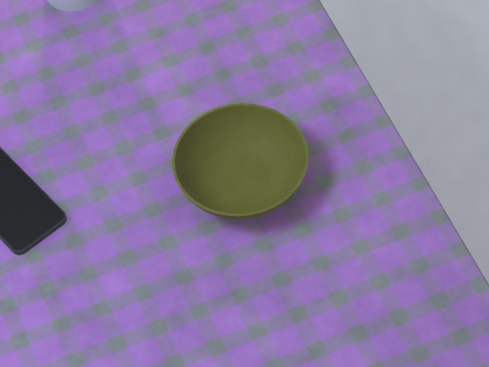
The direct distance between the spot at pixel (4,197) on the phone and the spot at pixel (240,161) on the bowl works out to 0.26 meters.
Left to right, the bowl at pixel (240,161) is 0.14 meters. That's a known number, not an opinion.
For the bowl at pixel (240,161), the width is 0.14 meters.
